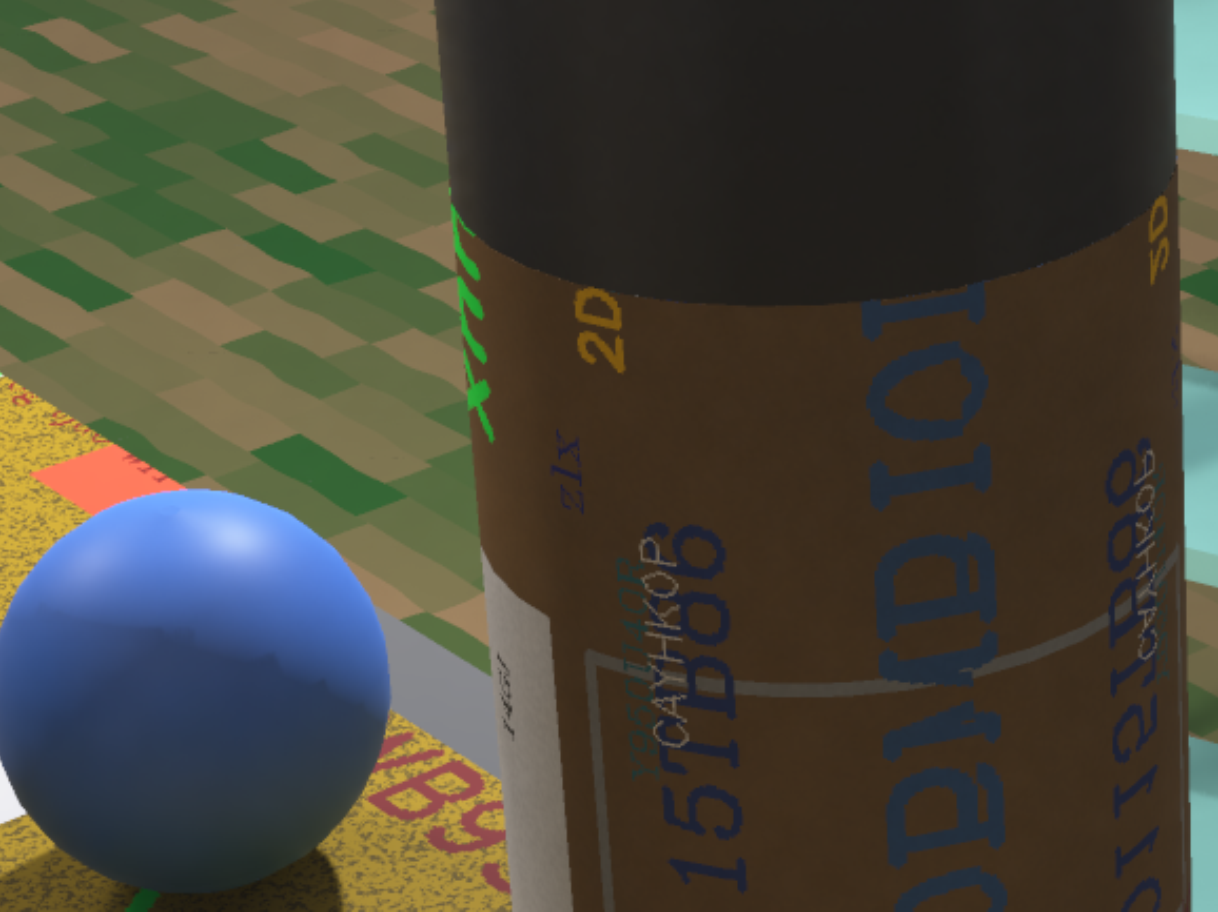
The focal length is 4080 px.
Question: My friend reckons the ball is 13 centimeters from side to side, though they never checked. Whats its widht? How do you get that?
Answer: Distance from the camera ≈ 56.9 cm
Edges: (10, 780), (369, 601)
Size in pixels = √((369 - 10)² + (780 - 601)²) = 401 px
Actual size = distance from the camera · size in pixels / focal length = 56.9 · 401 / 4080 = 5.6 cm
